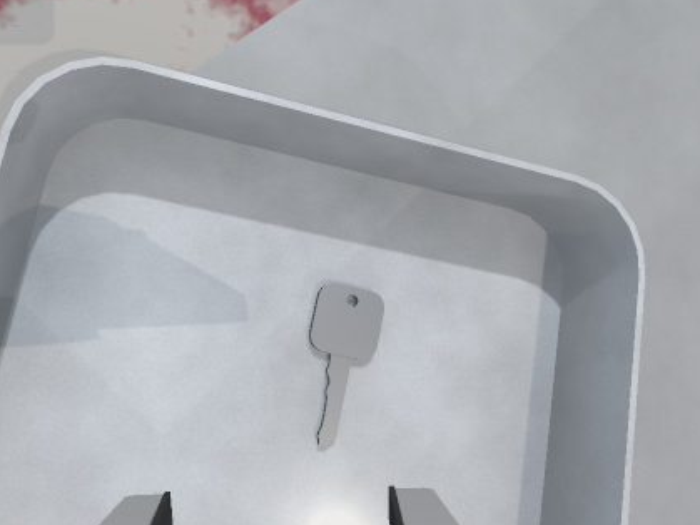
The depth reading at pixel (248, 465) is 0.178 m.
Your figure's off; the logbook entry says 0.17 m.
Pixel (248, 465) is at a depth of 0.17 m.
